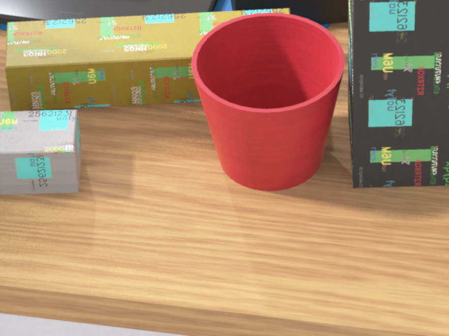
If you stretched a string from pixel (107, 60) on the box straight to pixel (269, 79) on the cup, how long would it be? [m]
Roughly 0.1m.
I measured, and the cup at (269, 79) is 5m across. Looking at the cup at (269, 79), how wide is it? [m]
About 0.08m, going by the photo. Is 5m a typo?
